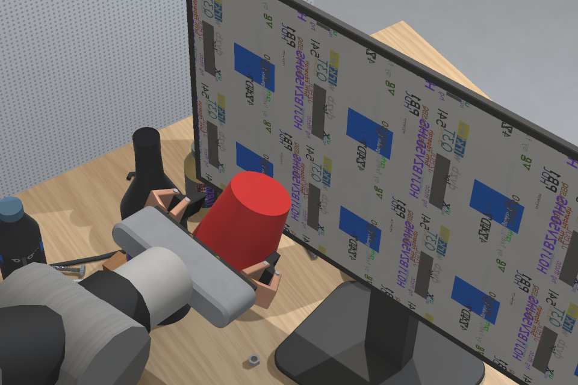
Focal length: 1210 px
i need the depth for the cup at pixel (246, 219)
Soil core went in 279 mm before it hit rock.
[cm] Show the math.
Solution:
Real size: about 7.3 cm
Edge pixels: (218, 197), (279, 242)
Size in pixels = sqrt((279 - 218)^2 + (242 - 197)^2) = 76 px
Distance from the camera = focal length * real size / size in pixels = 1210 * 7.3 / 76 = 116.2 cm
